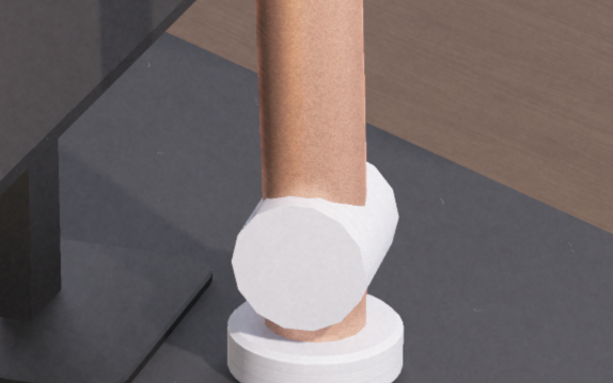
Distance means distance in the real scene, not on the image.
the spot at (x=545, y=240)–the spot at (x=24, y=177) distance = 0.42 meters
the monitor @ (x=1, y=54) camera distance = 2.13 meters
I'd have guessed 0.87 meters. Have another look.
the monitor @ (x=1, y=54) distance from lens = 2.13 meters
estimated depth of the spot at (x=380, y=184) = 2.21 meters
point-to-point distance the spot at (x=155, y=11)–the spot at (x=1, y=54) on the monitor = 0.3 meters
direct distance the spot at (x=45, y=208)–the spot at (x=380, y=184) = 0.23 meters
